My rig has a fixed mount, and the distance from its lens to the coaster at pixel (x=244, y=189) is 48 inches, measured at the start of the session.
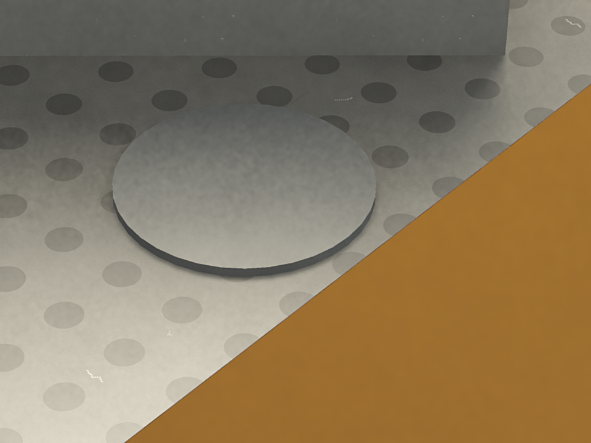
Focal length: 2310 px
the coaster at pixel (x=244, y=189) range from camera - 48 inches.
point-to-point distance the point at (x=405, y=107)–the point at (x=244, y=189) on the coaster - 5 inches.
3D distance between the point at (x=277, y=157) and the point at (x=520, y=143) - 34 inches.
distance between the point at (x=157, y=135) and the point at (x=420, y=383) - 43 inches.
